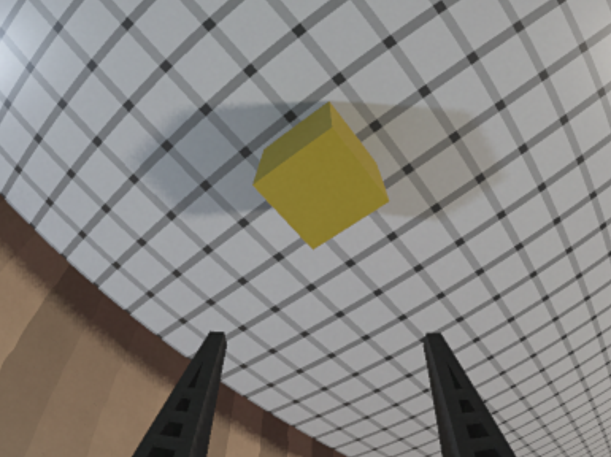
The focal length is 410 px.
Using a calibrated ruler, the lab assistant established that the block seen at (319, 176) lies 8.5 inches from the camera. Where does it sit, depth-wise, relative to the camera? 8.5 inches
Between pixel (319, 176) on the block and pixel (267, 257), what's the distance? 4.5 inches
